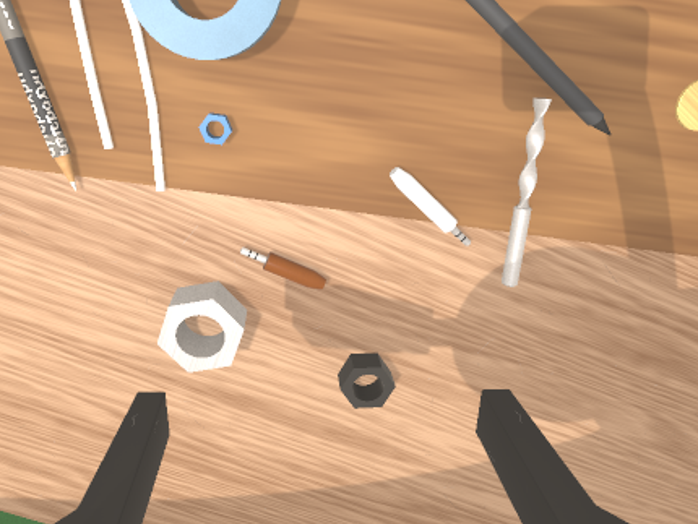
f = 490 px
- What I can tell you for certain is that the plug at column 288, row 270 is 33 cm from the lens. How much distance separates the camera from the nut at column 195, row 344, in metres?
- That's 0.343 meters.
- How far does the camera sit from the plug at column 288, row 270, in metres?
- The depth is 0.33 meters.
